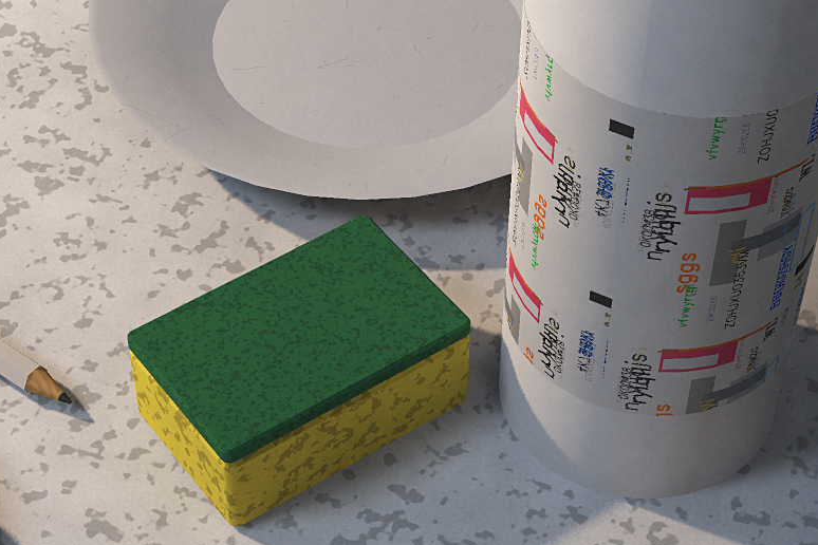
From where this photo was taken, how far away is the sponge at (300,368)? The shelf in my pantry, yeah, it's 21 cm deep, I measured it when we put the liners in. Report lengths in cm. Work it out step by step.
Actual span ≈ 9.6 cm
Edge pixels: (162, 441), (438, 288)
Apparent span = √((438 − 162)² + (441 − 288)²) = 316 px
Focal length ≈ 1950 px
Depth = focal length × actual span / apparent span = 1950 × 9.6 / 316 = 59.2 cm
